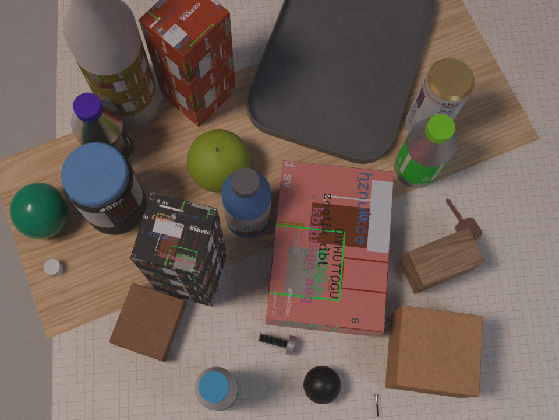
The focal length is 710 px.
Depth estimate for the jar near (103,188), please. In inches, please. About 29.6 in.
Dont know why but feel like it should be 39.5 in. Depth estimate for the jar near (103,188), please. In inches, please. Maybe 29.6 in.
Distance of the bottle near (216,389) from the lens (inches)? 27.4 in or so.
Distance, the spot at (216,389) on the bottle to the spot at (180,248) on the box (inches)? Around 5.8 in, point to point.
